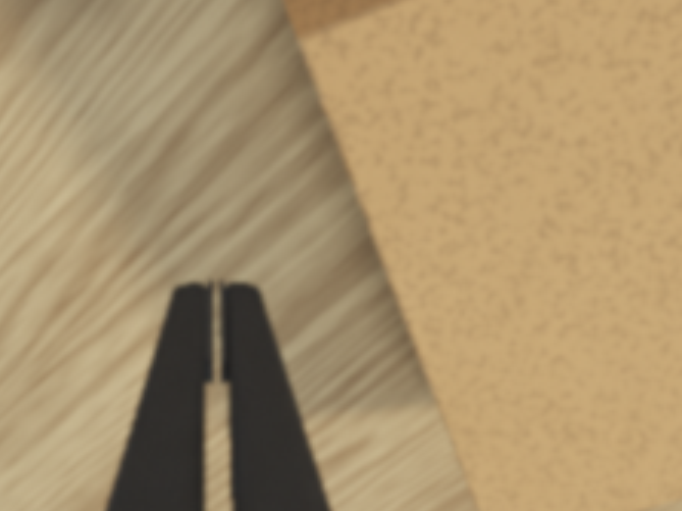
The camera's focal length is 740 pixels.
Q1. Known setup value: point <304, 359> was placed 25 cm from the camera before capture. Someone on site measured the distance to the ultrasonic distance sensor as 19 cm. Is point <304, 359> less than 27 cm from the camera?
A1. Yes.

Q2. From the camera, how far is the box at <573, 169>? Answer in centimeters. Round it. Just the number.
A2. 16

